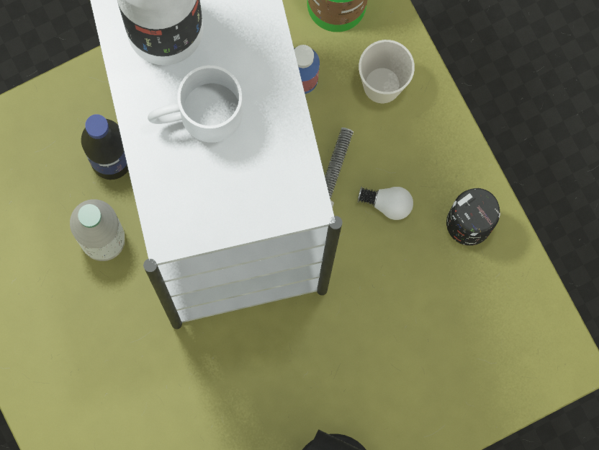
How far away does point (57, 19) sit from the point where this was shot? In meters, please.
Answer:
The camera is 3.47 m from point (57, 19).
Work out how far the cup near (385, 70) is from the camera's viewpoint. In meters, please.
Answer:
I'd say 2.76 m.
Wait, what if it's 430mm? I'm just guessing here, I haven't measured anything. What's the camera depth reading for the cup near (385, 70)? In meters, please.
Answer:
About 2.76 m.
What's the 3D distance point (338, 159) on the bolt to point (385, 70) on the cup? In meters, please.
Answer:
Around 0.16 m, point to point.
